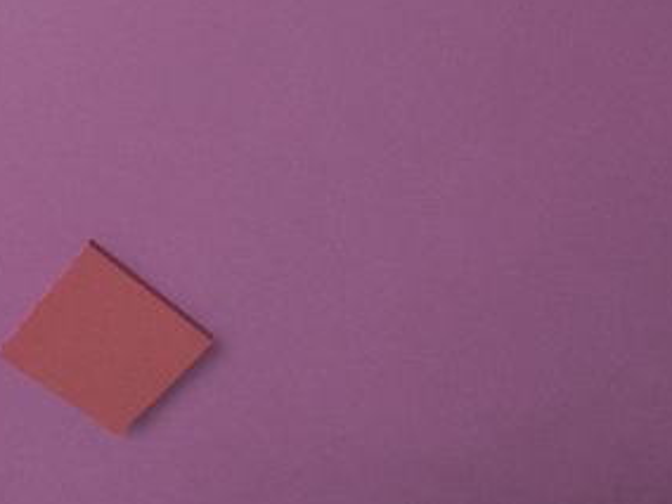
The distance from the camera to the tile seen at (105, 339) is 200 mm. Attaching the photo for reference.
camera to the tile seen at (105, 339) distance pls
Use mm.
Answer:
Using the given value, 200 mm.
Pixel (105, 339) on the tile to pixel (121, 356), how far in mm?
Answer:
8 mm
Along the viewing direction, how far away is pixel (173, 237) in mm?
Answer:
The depth is 200 mm.
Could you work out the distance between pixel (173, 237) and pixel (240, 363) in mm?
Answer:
Straight line: 51 mm.
